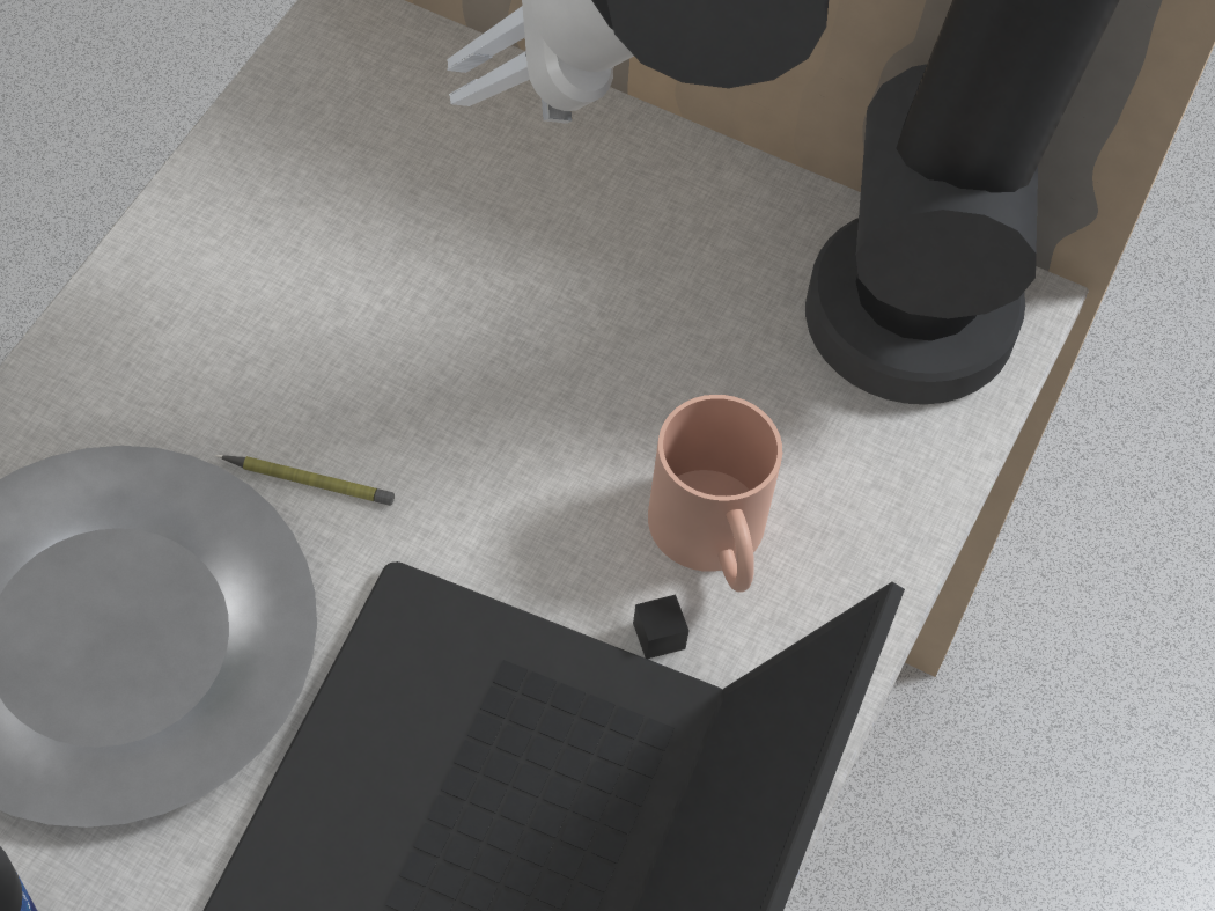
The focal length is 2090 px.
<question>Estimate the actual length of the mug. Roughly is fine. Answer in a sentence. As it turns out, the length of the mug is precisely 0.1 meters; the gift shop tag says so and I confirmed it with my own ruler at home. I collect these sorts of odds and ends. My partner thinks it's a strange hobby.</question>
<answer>The span of the mug along its longest direction is 0.1 meters.</answer>
